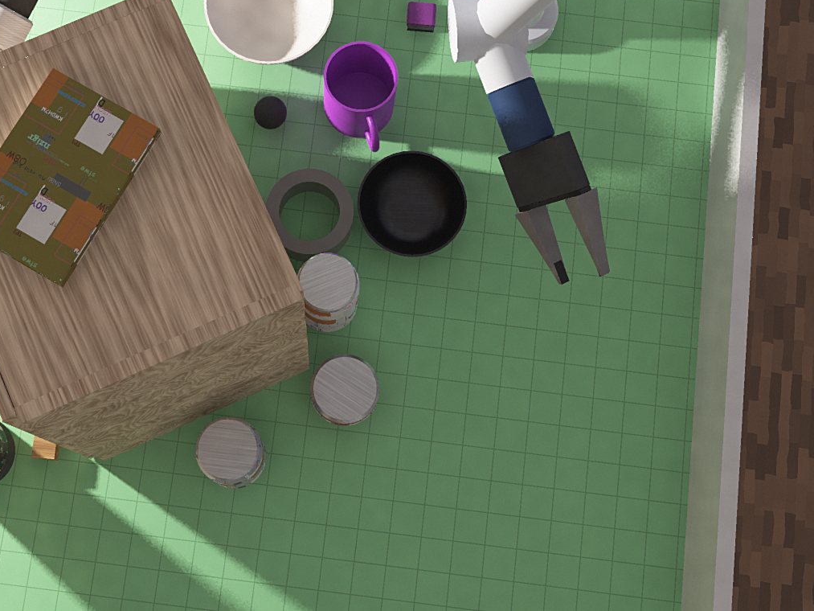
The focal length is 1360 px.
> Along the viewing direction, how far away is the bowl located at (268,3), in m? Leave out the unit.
1.8
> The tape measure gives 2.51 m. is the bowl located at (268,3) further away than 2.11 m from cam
Yes.
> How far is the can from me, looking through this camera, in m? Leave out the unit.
2.31
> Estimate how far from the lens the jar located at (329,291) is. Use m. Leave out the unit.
2.2
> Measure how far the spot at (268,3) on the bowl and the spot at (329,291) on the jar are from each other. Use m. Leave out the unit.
0.62
